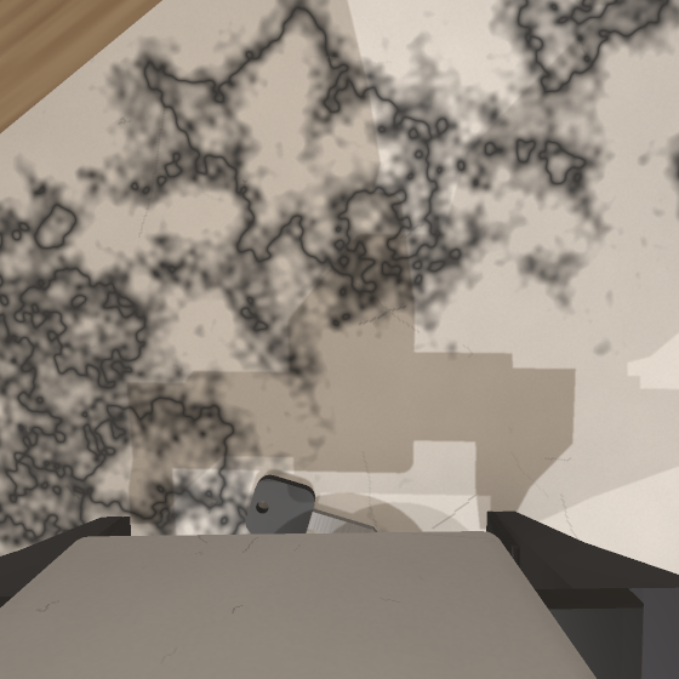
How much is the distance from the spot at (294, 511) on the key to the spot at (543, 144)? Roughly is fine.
13cm.

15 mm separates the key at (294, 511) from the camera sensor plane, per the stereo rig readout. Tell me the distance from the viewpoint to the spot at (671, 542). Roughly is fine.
15cm.

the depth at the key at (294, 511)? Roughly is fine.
About 15cm, going by the photo. Is 15 mm a typo?

